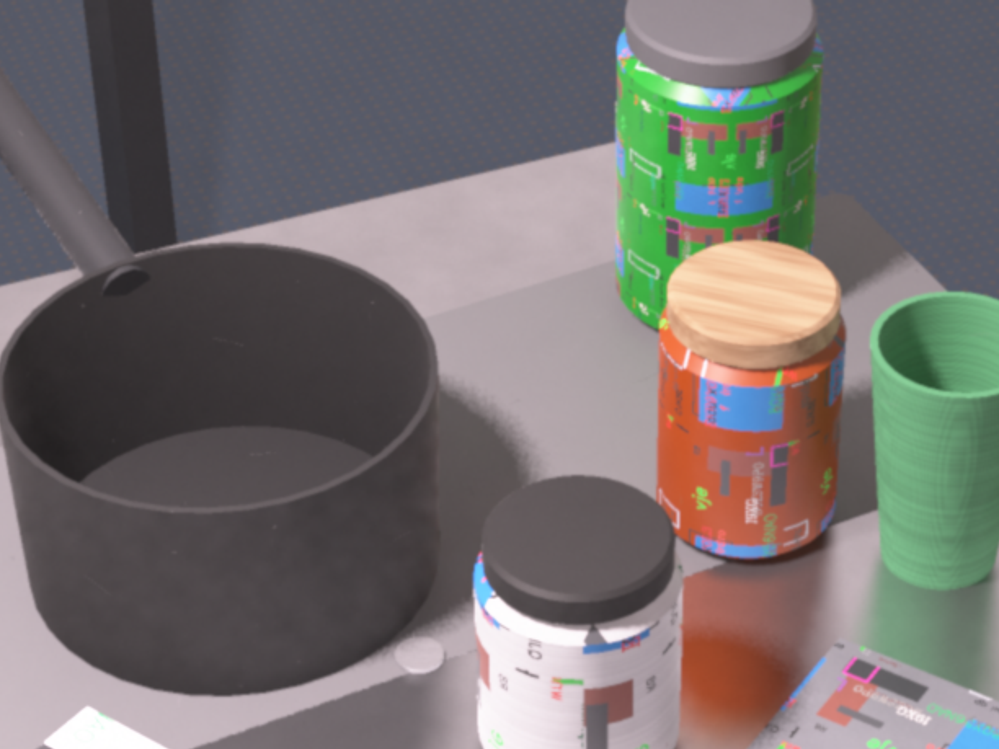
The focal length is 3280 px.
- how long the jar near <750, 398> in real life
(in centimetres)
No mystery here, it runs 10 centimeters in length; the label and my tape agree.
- 10 centimeters
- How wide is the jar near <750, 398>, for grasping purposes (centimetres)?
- roughly 6 centimeters
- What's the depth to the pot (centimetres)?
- roughly 109 centimeters
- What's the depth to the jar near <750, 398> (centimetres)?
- roughly 101 centimeters
